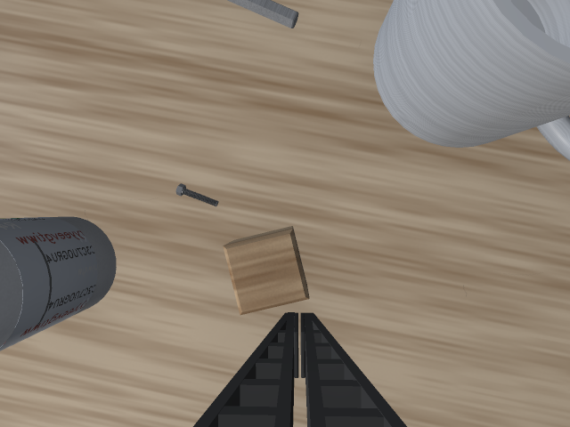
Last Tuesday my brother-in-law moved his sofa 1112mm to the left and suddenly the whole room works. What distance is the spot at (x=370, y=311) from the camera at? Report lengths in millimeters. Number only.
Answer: 153
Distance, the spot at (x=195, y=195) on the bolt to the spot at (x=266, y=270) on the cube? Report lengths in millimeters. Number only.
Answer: 51
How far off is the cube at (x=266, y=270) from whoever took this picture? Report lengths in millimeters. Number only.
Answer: 126
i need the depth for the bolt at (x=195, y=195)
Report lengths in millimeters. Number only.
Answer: 151
